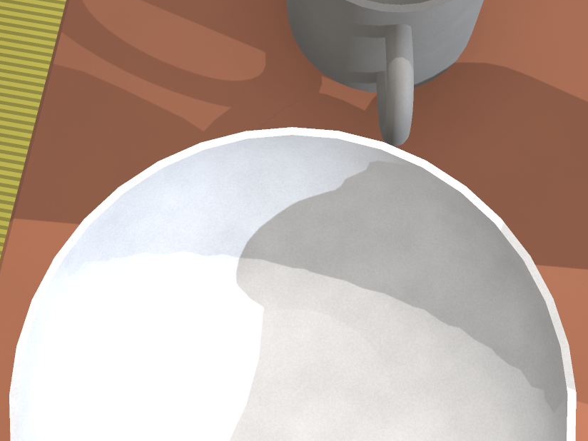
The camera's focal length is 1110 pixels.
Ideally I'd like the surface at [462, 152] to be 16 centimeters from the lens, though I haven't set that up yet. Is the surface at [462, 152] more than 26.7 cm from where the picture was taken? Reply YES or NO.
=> YES.
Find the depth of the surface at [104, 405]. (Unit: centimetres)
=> 41.9 cm.
